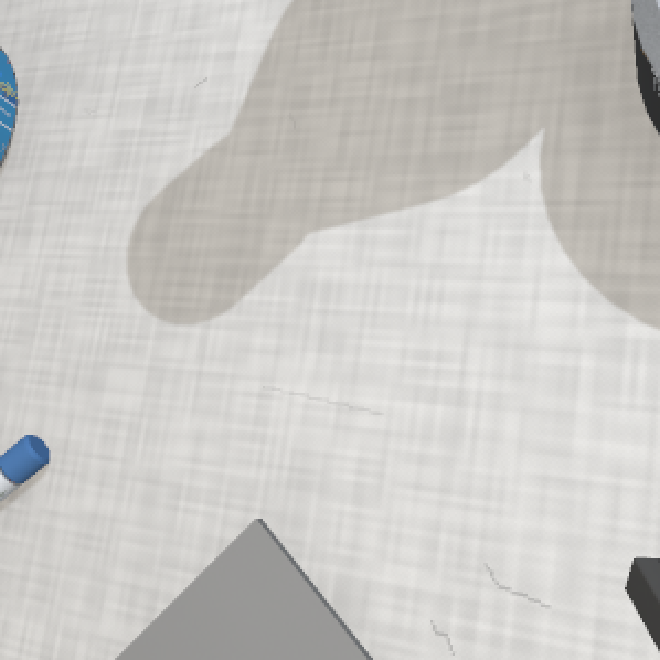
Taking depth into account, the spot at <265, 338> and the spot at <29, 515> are 8.2 cm apart.
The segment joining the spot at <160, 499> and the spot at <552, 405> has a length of 9.8 cm.
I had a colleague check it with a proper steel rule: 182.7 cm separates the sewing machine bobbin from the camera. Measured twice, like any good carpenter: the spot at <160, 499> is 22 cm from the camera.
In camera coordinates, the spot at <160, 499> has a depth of 22 cm.
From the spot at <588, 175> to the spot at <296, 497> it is 9.9 cm.
